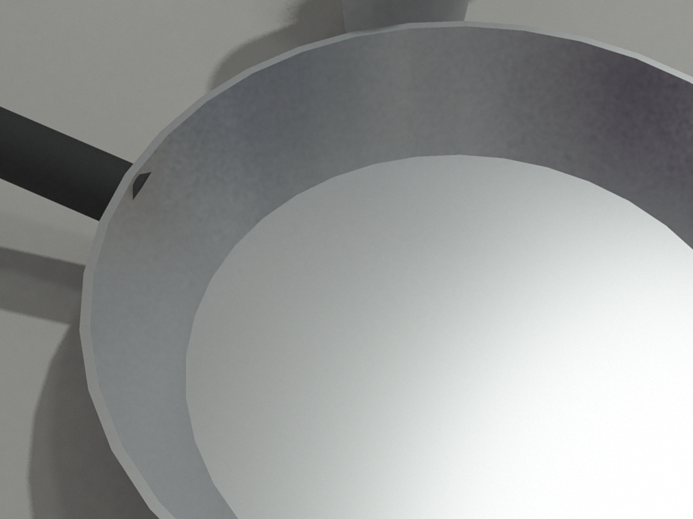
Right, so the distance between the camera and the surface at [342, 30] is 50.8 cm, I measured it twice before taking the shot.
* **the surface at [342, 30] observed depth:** 50.8 cm
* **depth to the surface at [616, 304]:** 41.4 cm
